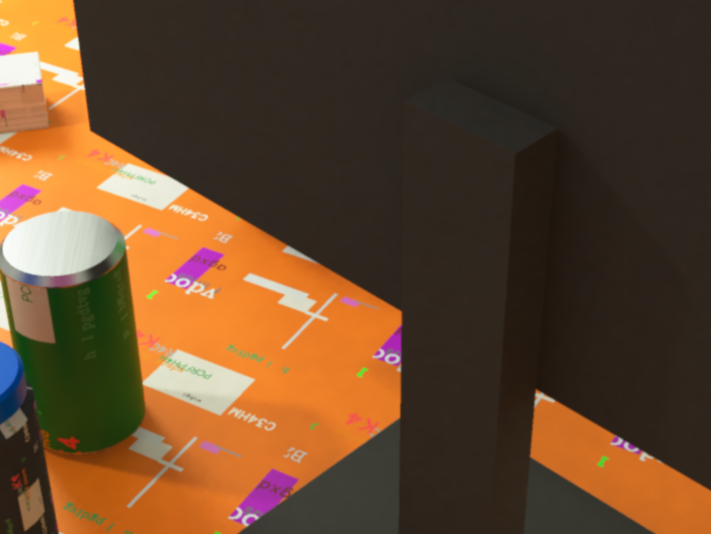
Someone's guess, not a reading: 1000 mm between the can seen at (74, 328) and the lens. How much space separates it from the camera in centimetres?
77.2cm
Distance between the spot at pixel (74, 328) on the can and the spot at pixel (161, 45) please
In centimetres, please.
15.3cm
